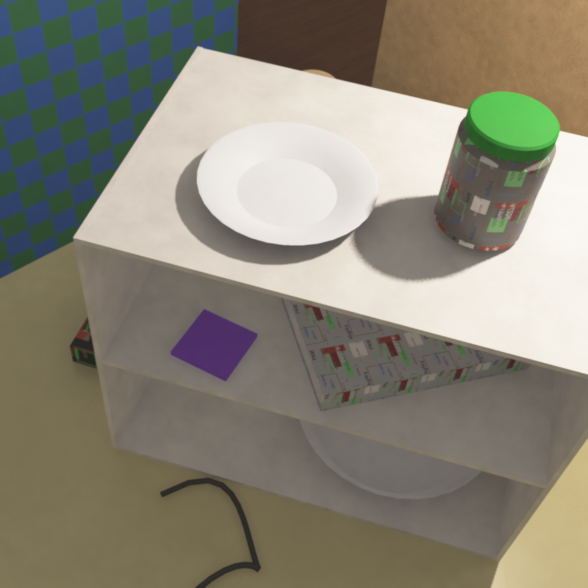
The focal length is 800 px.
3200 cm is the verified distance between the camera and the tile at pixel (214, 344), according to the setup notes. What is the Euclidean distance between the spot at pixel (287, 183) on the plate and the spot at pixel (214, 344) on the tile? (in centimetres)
19 cm
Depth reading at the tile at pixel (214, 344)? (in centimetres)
That 3200 cm doesn't fit this picture. I'd estimate 81 cm.
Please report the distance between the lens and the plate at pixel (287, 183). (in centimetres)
72 cm
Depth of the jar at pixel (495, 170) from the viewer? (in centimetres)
62 cm
